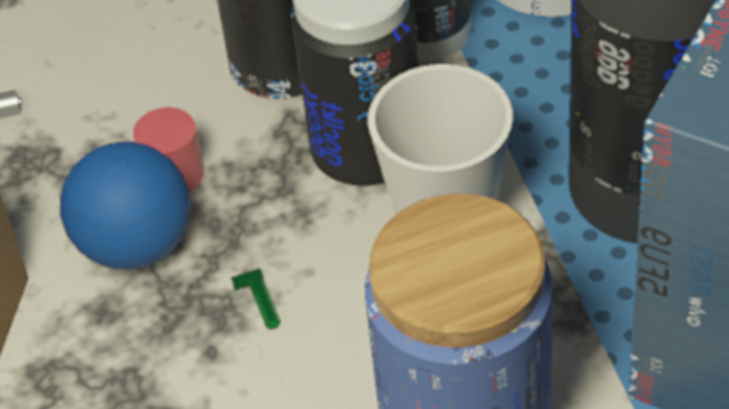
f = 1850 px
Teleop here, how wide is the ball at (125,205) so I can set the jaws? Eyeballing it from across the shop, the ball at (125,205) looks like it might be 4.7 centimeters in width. 6.5 centimeters
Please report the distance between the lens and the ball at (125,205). 92.6 centimeters
